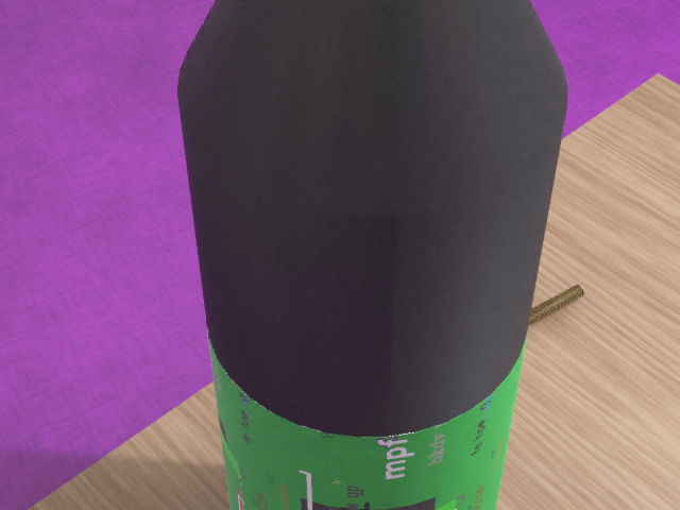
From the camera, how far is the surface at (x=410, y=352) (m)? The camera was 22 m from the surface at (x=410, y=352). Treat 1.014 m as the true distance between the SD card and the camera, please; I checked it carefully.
About 0.272 m, going by the photo. Is 22 m a typo?

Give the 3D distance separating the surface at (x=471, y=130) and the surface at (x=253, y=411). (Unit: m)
About 0.107 m.

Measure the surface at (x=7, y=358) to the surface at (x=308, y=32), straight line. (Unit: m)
About 0.324 m.

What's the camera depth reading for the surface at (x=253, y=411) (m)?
About 0.307 m.

